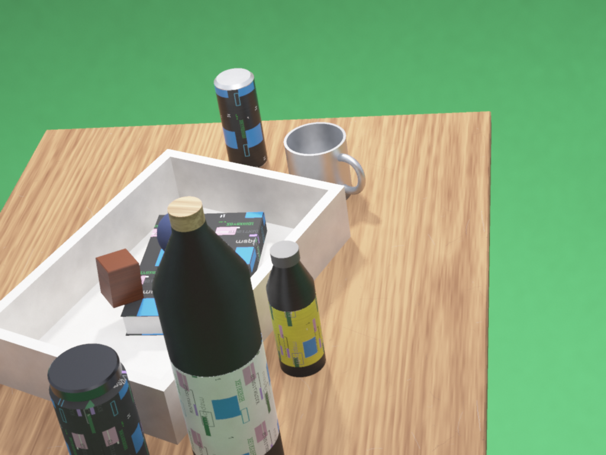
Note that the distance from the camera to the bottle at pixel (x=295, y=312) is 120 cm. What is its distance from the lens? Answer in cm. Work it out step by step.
Distance from the camera = 120.0 cm (given)
Answer: 120.0 cm
